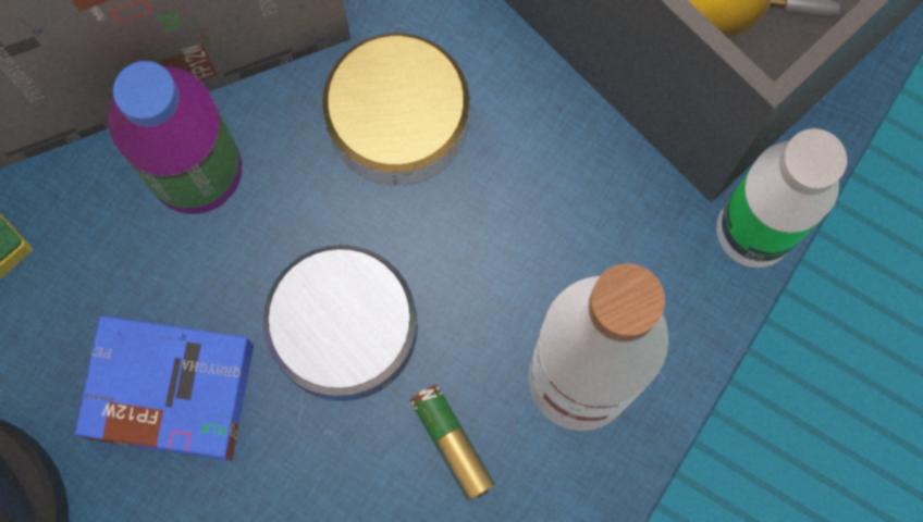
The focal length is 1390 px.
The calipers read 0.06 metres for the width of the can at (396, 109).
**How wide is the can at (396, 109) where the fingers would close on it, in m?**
0.06 metres

